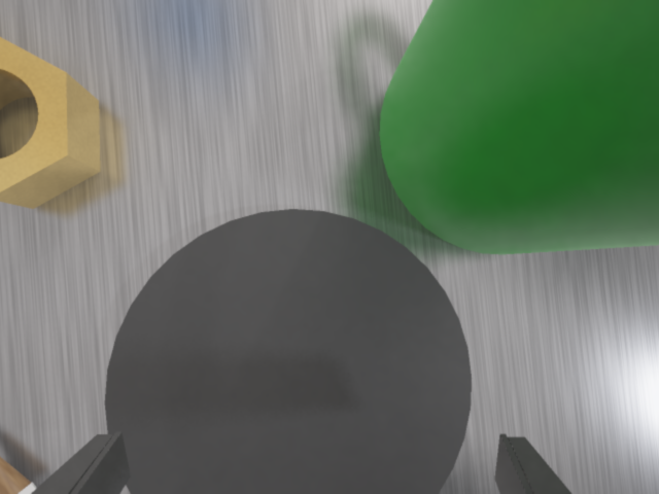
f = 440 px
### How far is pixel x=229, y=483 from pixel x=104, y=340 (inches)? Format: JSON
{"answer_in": 1.9}

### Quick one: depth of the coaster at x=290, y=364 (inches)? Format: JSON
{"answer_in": 4.5}

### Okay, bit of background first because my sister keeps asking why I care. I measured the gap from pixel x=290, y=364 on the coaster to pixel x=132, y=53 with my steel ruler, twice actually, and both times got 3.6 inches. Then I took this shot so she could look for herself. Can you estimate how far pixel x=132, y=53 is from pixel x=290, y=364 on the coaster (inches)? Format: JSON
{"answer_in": 3.6}

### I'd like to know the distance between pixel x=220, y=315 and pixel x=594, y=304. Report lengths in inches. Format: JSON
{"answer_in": 4.2}

